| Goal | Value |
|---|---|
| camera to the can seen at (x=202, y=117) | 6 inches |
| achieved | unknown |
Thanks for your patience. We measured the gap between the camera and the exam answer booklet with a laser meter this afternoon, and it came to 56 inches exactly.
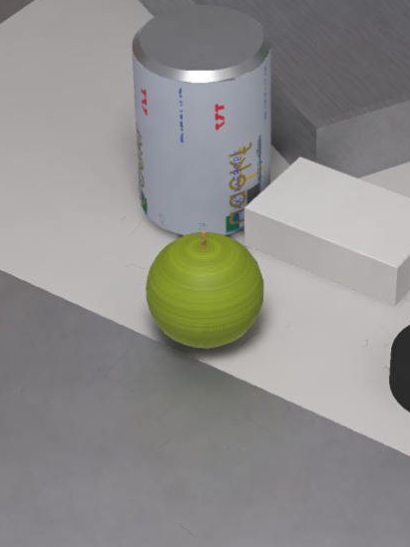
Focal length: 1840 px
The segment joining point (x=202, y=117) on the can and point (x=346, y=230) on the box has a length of 4 inches.
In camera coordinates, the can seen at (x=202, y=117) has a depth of 38 inches.
